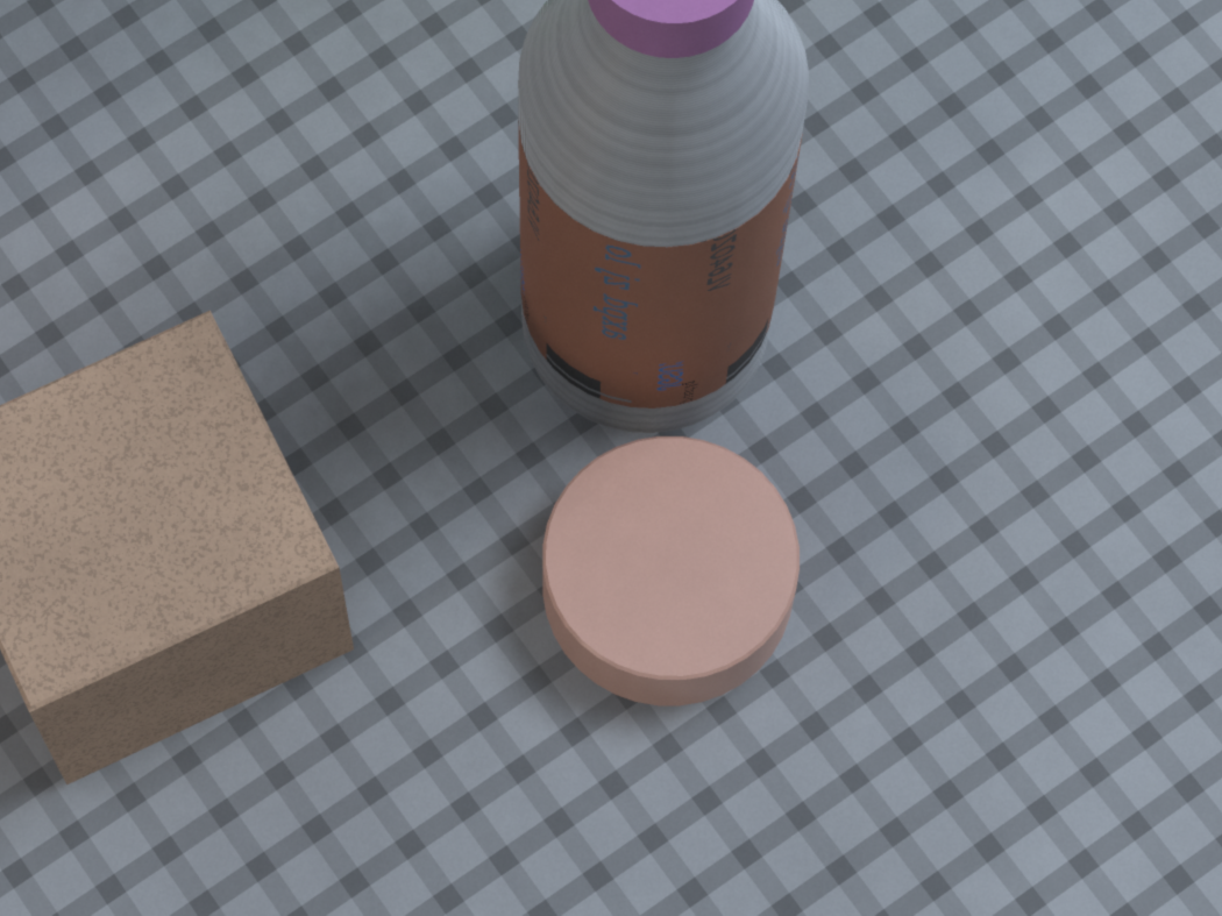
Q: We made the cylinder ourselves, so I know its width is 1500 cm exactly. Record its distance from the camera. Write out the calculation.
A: 1500 cm can't be right, so I'll go by the picture.
True size: about 5.2 cm
Edges: (542, 570), (798, 570)
Apparent size = 798 - 542 = 256 px
Focal length: about 3410 px
Distance from the camera = focal length * true size / apparent size = 3410 * 5.2 / 256 = 69.3 cm
